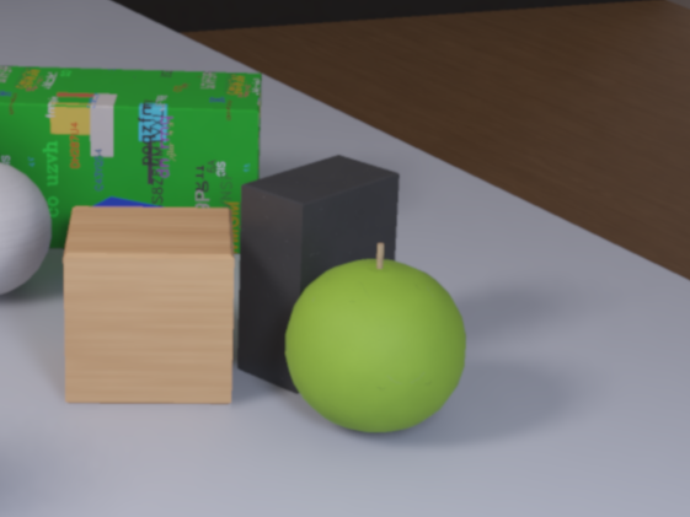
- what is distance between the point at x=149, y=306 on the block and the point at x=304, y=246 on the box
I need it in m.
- ~0.068 m.
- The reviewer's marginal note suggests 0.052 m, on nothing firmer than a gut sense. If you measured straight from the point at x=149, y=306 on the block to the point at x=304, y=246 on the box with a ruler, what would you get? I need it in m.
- ~0.068 m.
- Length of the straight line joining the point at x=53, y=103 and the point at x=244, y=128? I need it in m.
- ~0.095 m.
